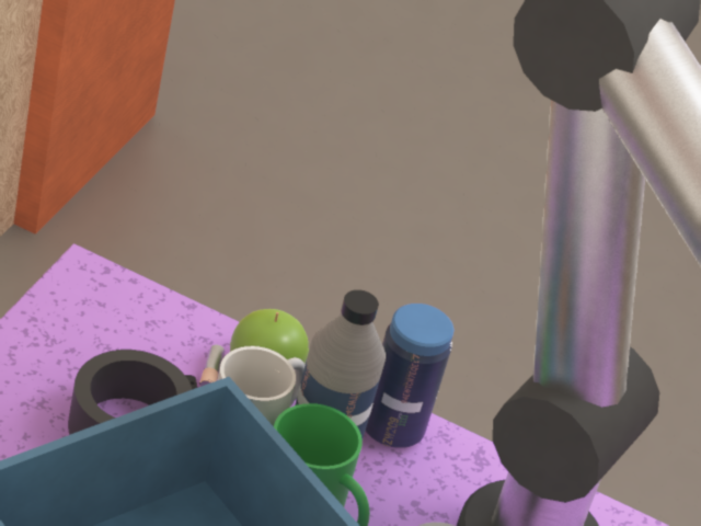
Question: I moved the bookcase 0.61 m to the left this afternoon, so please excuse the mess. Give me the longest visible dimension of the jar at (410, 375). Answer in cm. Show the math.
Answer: Distance ~ 200.5 cm
Edge pixels: (391, 446), (427, 304)
Span in pixels = sqrt((427 - 391)**2 + (446 - 304)**2) = 146 px
Focal length ~ 2250 px
Physical span = distance * span in pixels / focal length = 200.5 * 146 / 2250 = 13.0 cm
